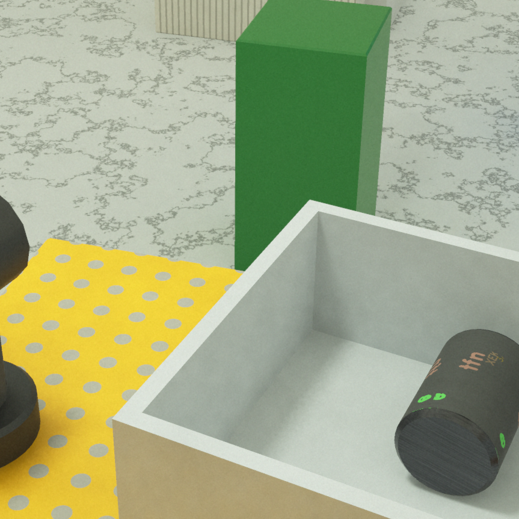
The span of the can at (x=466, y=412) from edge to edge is 3 inches.
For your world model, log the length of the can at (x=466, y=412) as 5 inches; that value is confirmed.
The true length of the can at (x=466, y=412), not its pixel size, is 5 inches.
